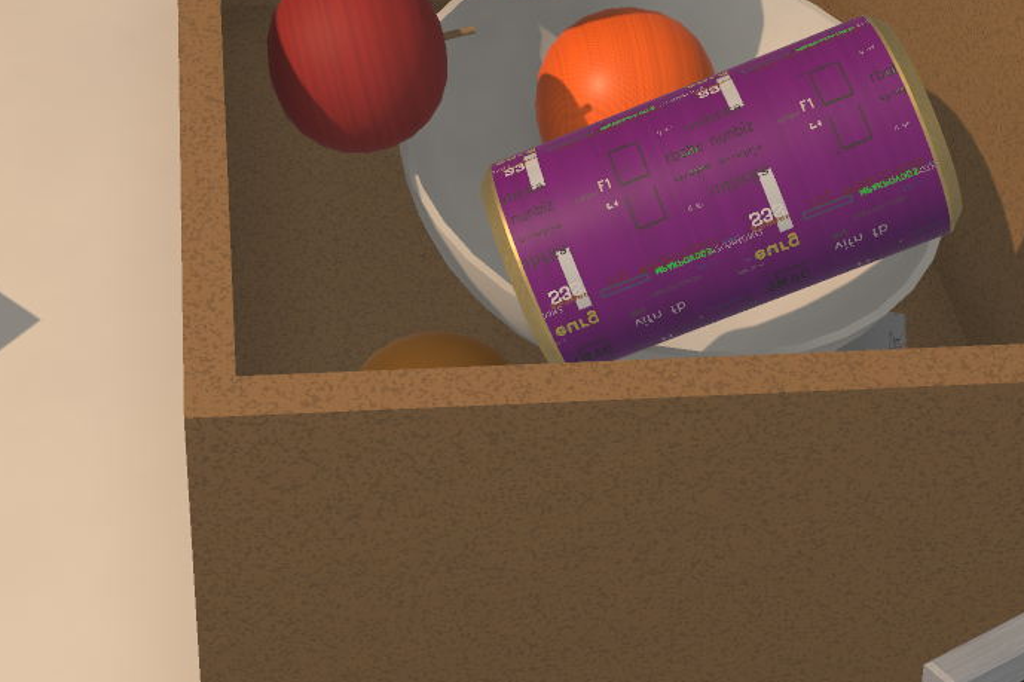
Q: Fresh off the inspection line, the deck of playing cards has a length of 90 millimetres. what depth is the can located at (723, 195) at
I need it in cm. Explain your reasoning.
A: Physical size ≈ 12.1 cm
Opposite edges: (512, 281), (934, 112)
Apparent size = √((934 − 512)² + (281 − 112)²) = 455 px
Focal length ≈ 1870 px
Distance from the camera = focal length × physical size / apparent size = 1870 × 12.1 / 455 = 49.7 cm
